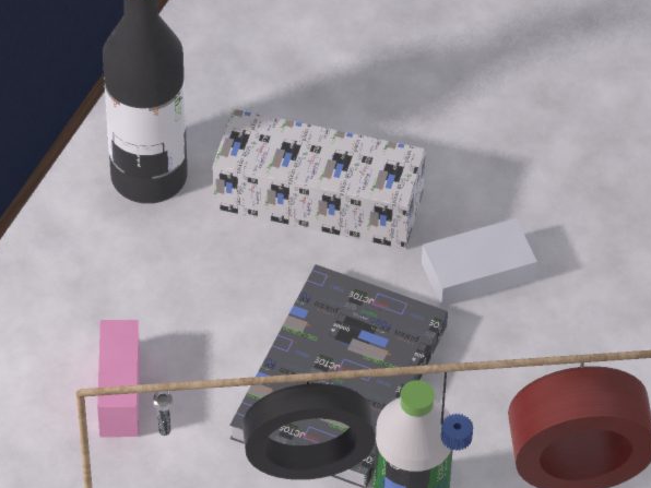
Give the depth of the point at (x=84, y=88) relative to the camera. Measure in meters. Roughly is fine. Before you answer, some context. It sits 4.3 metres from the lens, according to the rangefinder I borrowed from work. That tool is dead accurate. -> 4.3 metres
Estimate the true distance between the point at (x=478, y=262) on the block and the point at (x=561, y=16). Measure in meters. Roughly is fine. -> 0.4 metres
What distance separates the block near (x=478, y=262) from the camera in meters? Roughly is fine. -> 3.2 metres
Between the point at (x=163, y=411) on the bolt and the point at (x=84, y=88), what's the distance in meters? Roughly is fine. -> 1.7 metres
